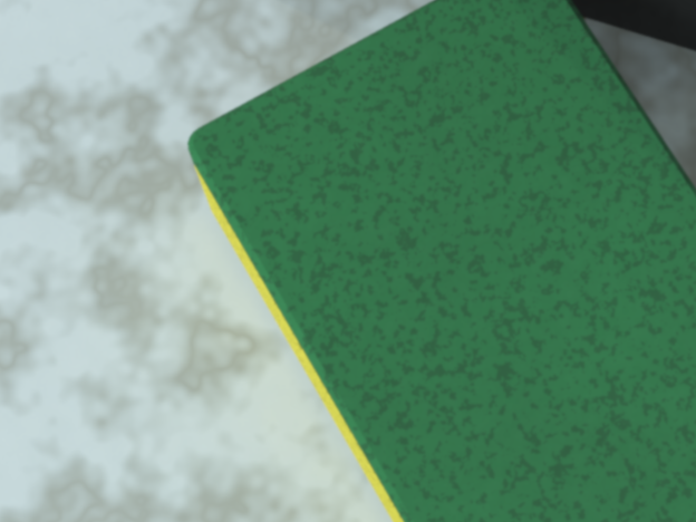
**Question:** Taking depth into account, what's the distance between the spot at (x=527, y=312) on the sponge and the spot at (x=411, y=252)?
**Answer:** 0.8 inches.

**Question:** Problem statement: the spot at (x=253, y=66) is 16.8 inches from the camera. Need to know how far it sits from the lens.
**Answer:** 16.8 inches.

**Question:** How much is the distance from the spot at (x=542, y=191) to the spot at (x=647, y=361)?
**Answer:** 1.3 inches.

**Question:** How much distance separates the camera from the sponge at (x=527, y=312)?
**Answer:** 14.9 inches.

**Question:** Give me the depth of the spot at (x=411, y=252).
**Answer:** 15.1 inches.

